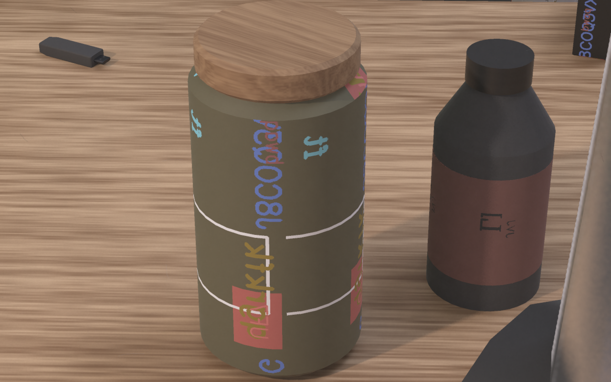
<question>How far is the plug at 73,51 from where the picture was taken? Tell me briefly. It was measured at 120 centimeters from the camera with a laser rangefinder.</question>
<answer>It's 120 centimeters away.</answer>
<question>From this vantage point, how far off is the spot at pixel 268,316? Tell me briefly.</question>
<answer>Depth: 82 centimeters.</answer>
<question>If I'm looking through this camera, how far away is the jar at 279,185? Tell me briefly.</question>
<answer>It's 77.3 centimeters away.</answer>
